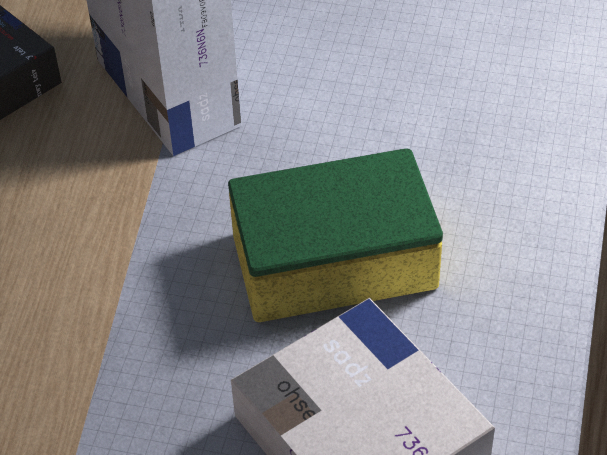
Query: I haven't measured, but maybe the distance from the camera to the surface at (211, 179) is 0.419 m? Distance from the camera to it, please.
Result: 0.719 m.
